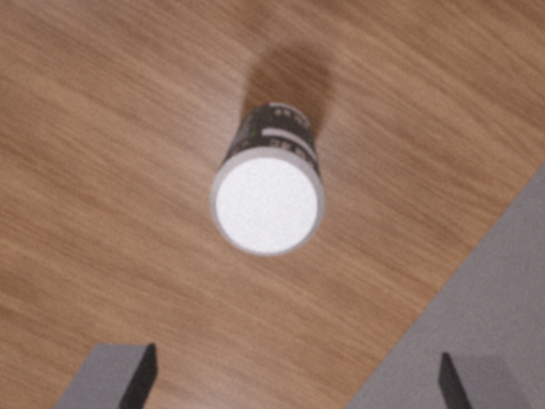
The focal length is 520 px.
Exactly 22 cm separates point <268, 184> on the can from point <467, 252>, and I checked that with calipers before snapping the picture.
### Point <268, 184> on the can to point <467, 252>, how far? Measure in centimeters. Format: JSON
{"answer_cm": 22}

